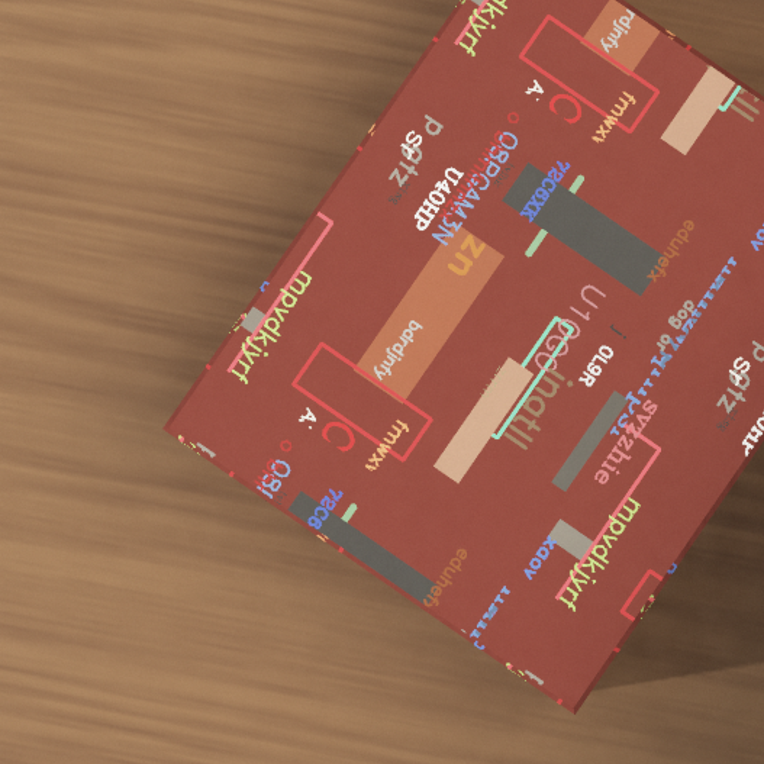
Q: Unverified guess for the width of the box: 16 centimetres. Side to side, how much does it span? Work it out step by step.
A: Distance ≈ 44.6 cm
Opposite edges: (337, 177), (749, 460)
Size in pixels = √((749 − 337)² + (460 − 177)²) = 500 px
Focal length ≈ 3030 px
Actual size = distance × size in pixels / focal length = 44.6 × 500 / 3030 = 7.4 cm
